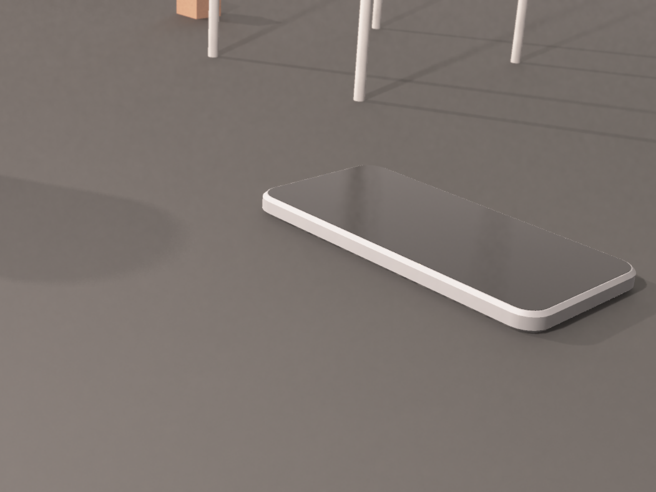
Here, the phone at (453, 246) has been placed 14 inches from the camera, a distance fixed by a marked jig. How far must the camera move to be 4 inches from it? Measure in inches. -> That comes to 10 inches.
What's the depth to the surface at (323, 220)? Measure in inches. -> Depth: 14.6 inches.
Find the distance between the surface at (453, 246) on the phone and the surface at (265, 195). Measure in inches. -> 2.9 inches
